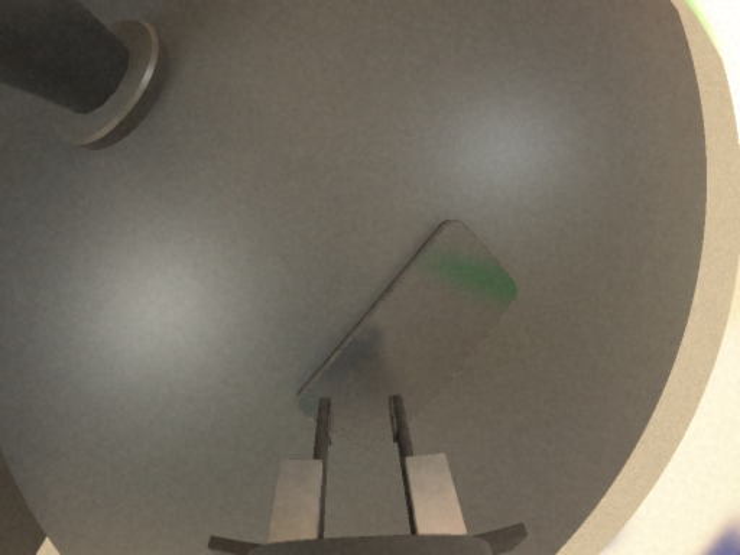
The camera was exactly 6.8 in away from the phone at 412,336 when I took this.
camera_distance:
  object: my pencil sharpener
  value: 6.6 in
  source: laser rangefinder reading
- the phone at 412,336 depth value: 6.8 in
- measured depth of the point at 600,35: 6.9 in
